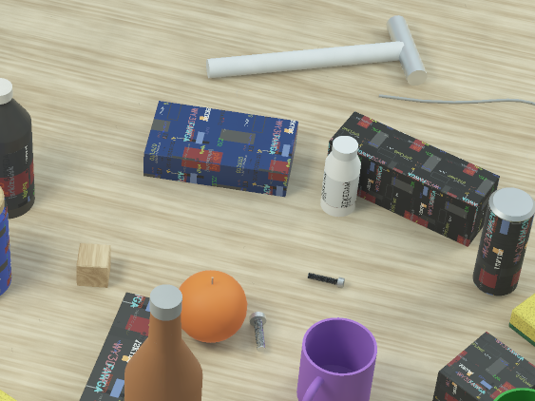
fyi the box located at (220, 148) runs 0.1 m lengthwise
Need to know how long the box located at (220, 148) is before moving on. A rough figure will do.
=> 0.1 m
